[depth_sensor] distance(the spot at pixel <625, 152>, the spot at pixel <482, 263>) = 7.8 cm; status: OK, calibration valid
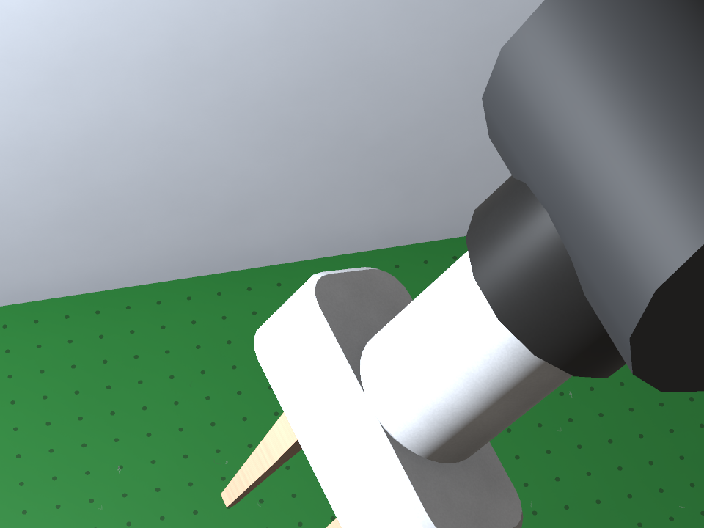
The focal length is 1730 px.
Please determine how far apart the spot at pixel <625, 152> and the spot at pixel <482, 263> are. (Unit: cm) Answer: 7.8 cm
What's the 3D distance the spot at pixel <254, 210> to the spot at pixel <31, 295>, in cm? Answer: about 16.6 cm
